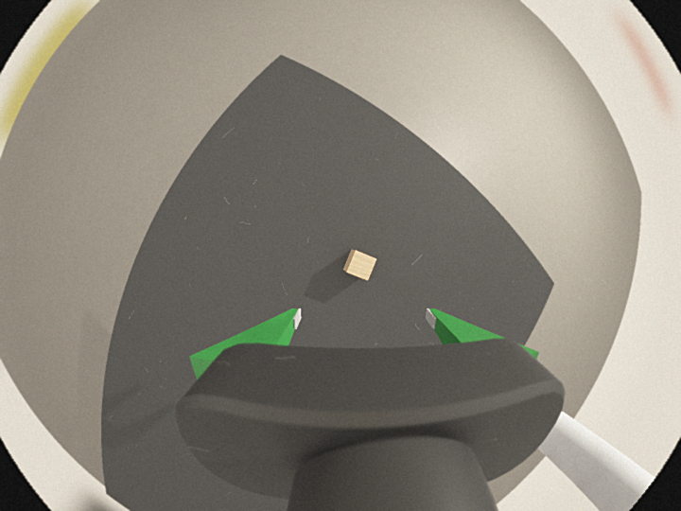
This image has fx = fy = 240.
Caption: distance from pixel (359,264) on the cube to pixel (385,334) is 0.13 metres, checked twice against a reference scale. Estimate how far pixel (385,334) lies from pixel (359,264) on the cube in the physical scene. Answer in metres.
0.13 metres
